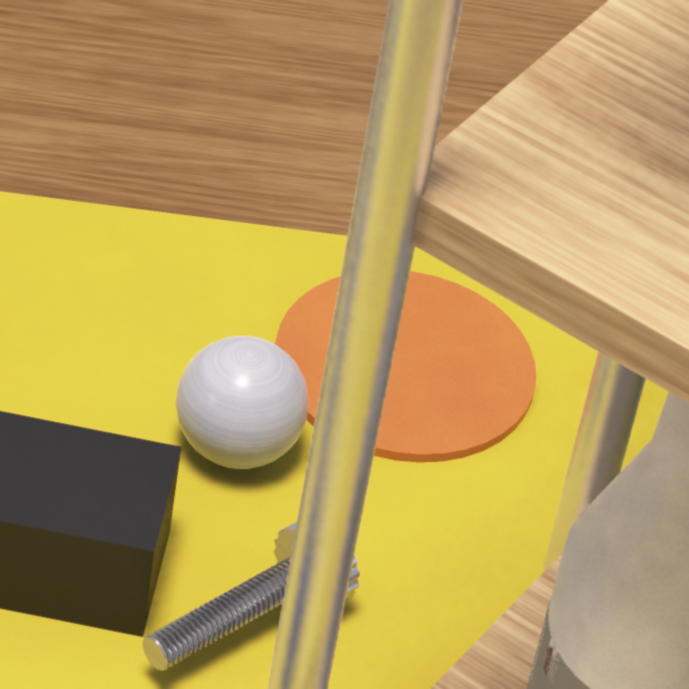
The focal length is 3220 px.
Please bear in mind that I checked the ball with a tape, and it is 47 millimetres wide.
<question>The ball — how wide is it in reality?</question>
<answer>47 millimetres.</answer>
